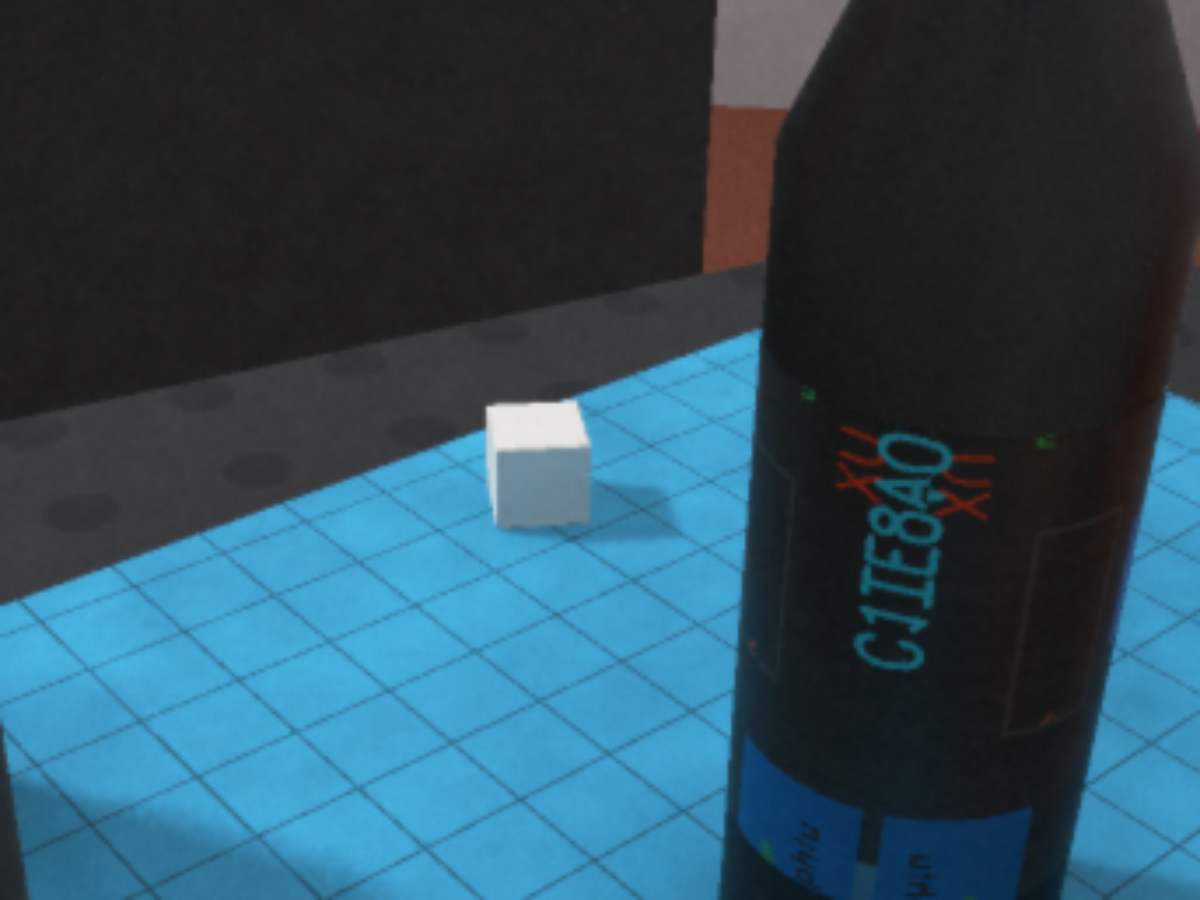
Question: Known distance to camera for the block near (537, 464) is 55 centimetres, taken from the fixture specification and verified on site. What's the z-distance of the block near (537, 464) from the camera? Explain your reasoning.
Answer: Depth = 55.0 cm (given)
So the depth is 55.0 cm.
